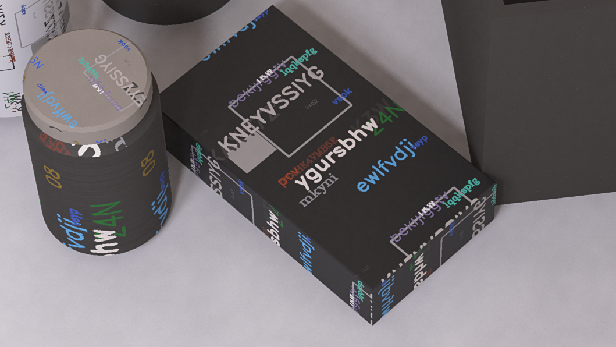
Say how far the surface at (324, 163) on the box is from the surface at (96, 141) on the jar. 14 centimeters
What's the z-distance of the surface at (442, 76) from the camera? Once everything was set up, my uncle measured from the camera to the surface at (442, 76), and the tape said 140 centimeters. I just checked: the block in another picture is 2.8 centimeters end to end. 140 centimeters
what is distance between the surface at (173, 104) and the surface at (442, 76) 16 centimeters
